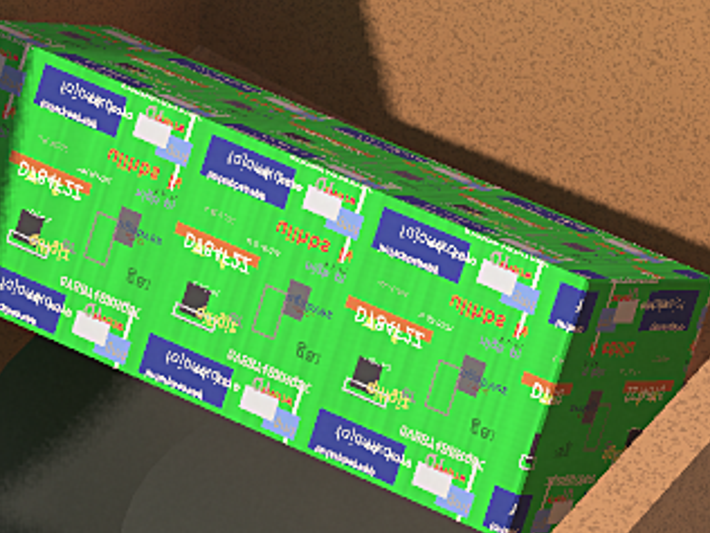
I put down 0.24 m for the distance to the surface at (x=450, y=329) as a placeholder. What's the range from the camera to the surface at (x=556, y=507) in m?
It's about 1.68 m away.
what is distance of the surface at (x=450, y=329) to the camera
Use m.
Its depth is about 1.67 m.
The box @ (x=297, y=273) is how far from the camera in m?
1.7 m, roughly.
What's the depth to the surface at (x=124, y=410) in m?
Around 1.79 m.
